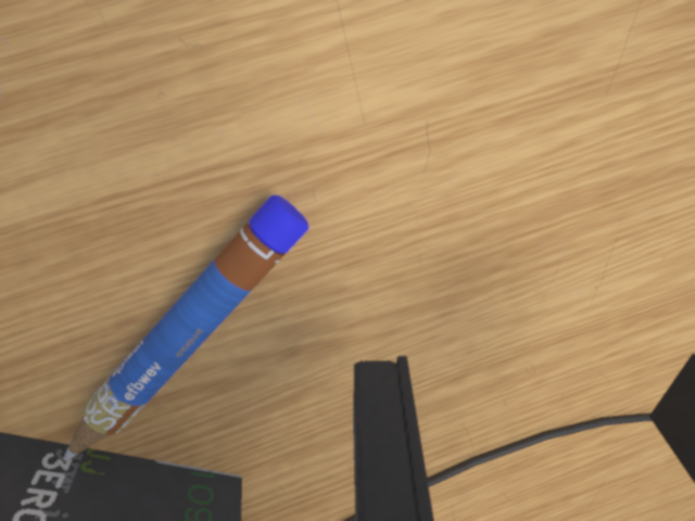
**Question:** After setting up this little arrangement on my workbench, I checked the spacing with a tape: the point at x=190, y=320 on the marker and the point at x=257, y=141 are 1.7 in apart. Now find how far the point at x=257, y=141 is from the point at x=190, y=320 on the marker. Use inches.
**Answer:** Straight line: 1.7 in.

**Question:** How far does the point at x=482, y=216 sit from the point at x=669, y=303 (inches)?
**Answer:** It comes to 3.4 in.

